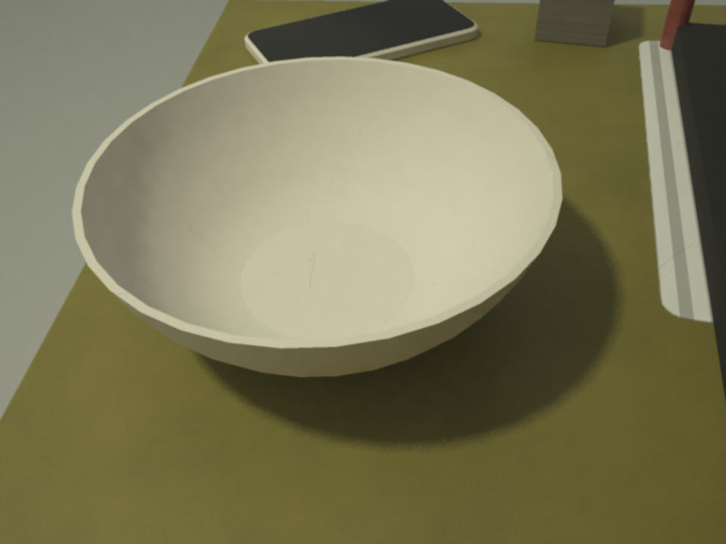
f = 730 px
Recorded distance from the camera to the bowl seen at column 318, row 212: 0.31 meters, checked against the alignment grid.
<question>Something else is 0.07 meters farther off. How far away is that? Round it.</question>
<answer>0.38 meters.</answer>
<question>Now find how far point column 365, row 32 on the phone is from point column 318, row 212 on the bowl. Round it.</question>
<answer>0.17 meters.</answer>
